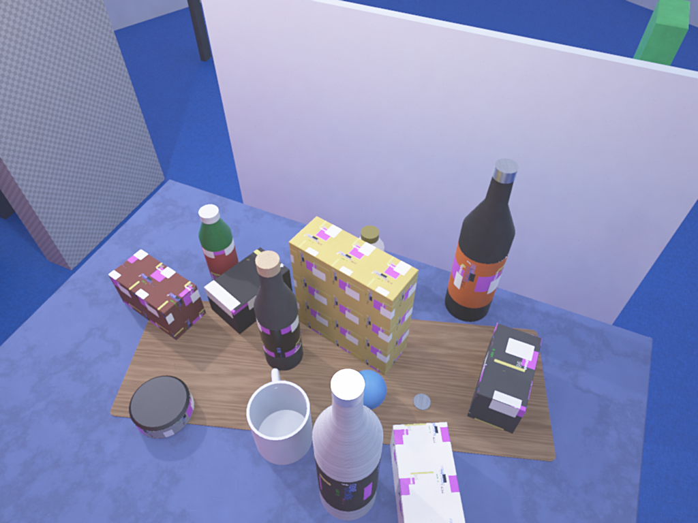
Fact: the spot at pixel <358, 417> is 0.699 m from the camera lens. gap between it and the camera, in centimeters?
From what you told me, 69.9 centimeters.

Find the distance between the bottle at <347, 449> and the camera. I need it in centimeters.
The camera is 73 centimeters from the bottle at <347, 449>.

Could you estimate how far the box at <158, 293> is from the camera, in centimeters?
The depth is 113.5 centimeters.

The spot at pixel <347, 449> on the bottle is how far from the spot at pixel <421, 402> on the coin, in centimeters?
38.7 centimeters

